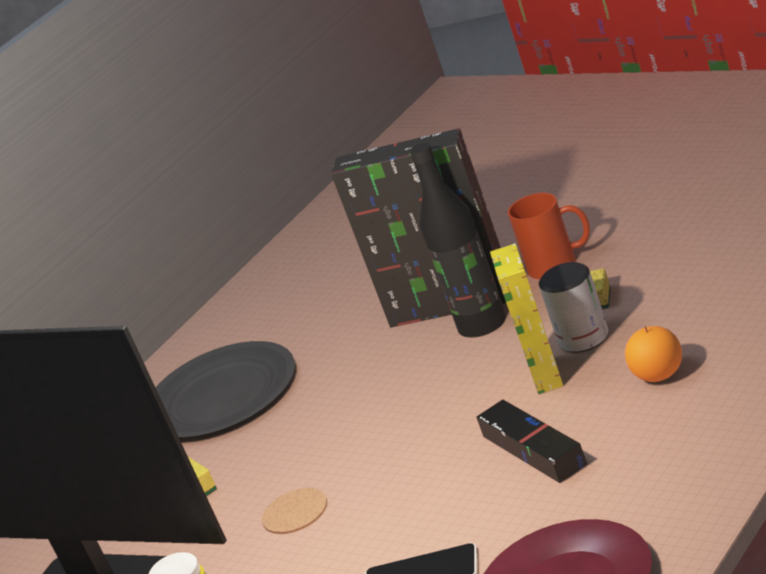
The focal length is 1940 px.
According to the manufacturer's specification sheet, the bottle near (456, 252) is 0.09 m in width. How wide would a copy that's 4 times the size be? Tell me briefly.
That comes to 0.36 m.
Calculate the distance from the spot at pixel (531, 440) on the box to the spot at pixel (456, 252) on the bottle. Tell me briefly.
0.45 m
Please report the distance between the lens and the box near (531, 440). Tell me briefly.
The camera is 3.04 m from the box near (531, 440).
